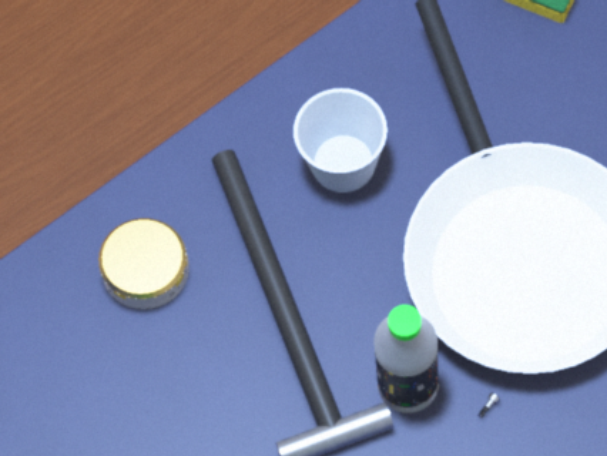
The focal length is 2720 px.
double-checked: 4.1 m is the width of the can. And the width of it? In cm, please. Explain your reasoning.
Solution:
4.1 m can't be right, so I'll go by the picture.
Distance ≈ 262.0 cm
Opposite edges: (101, 274), (185, 253)
Apparent span = √((185 − 101)² + (274 − 253)²) = 87 px
True span = distance × apparent span ÷ focal length = 262.0 × 87 ÷ 2720 = 8.4 cm
